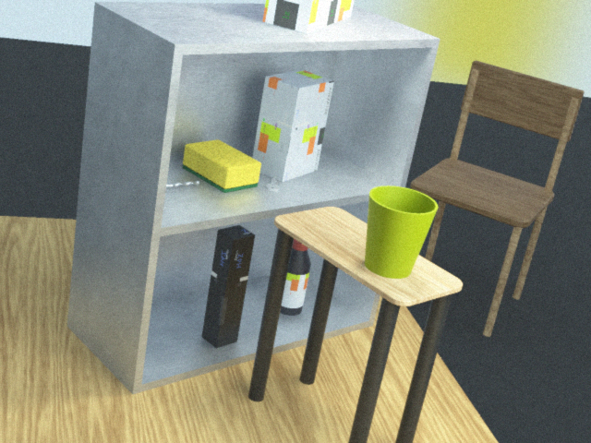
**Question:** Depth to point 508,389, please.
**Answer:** approx. 122 inches

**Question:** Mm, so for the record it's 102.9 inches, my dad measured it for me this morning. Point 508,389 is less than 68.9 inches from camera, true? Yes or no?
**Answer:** no

